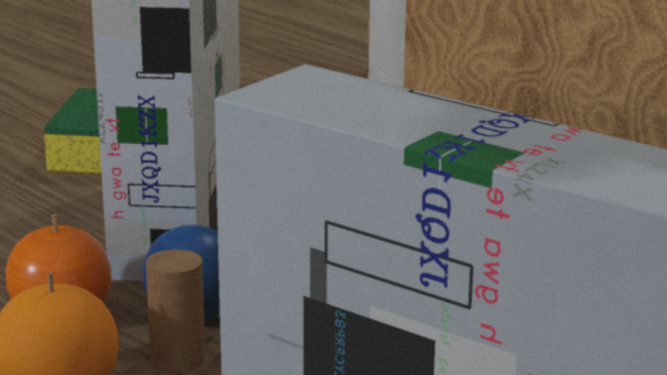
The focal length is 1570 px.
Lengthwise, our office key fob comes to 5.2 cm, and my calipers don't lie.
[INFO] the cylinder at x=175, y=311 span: 6.6 cm
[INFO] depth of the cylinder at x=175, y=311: 84.4 cm
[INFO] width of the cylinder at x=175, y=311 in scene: 3 cm
